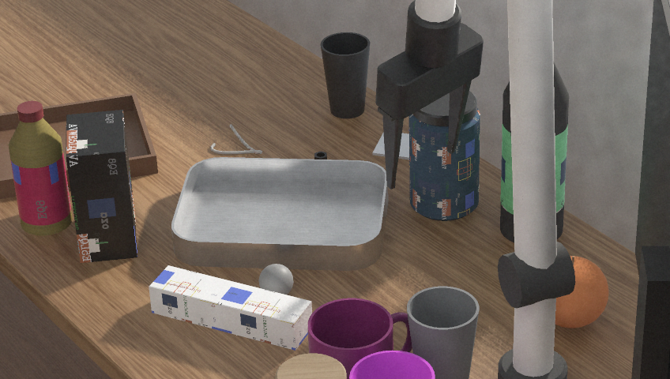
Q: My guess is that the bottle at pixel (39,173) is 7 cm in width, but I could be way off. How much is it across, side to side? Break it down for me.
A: Depth ≈ 209.9 cm
Opposite edges: (13, 172), (64, 164)
Size in pixels = sqrt((64 - 13)^2 + (172 - 164)^2) = 52 px
Focal length ≈ 1740 px
Physical size = depth * size in pixels / focal length = 209.9 * 52 / 1740 = 6.3 cm
